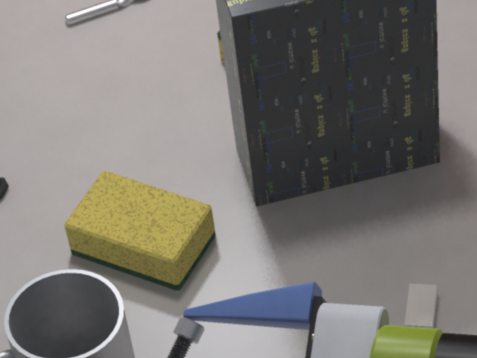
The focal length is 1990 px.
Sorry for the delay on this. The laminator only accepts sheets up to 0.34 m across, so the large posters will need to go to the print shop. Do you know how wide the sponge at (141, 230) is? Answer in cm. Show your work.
Depth ~ 153.4 cm
Edge pixels: (125, 273), (154, 187)
Size in pixels = sqrt((154 - 125)**2 + (273 - 187)**2) = 91 px
Physical size = depth * size in pixels / focal length = 153.4 * 91 / 1990 = 7.0 cm
